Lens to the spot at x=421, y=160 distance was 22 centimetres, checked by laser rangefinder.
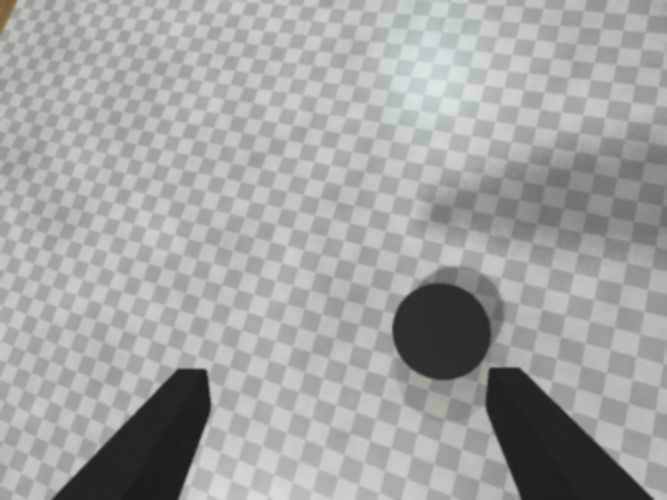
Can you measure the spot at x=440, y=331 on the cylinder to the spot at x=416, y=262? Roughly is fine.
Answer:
4 centimetres
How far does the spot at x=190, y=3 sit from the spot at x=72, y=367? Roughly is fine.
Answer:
23 centimetres
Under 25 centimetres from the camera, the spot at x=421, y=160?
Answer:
yes
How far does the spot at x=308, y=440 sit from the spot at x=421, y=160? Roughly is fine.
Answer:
14 centimetres
